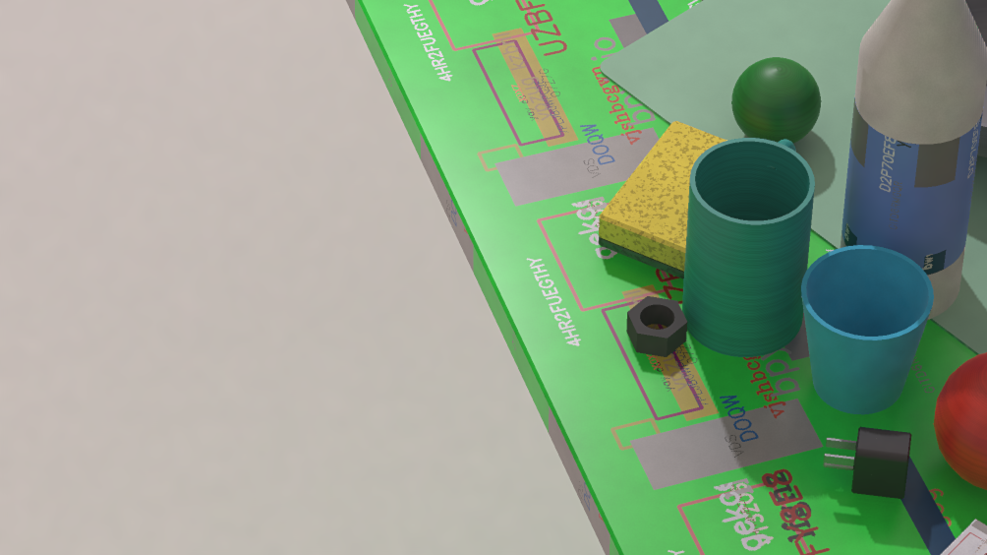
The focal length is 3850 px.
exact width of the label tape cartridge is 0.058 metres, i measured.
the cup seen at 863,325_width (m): 0.07
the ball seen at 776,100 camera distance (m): 2.42
